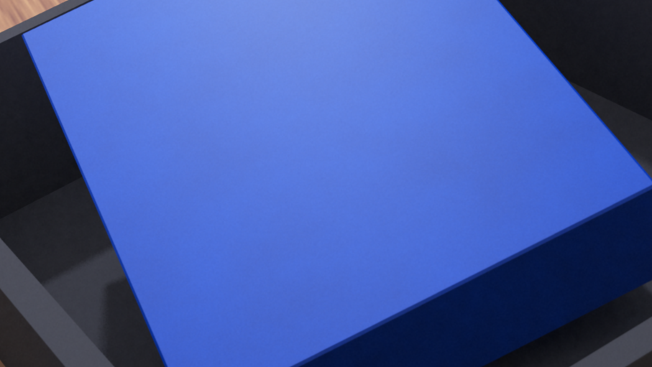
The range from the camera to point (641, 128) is 65.5 cm.
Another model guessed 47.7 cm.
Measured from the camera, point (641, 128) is 65.5 cm away.
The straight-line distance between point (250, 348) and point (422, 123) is 10 cm.
